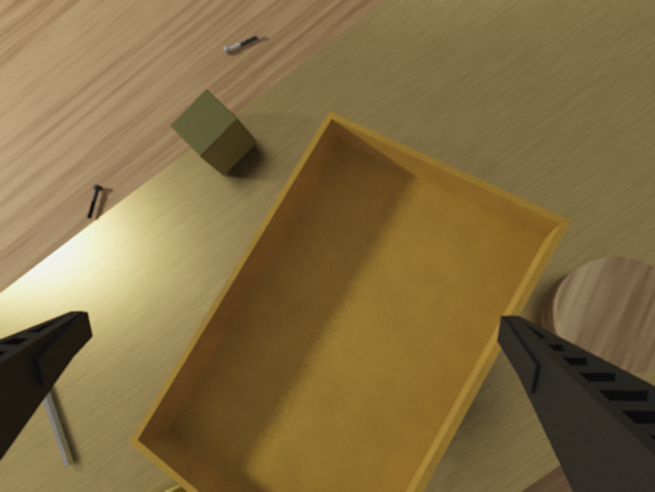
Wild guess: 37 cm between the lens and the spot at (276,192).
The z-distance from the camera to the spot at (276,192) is 26.7 cm.
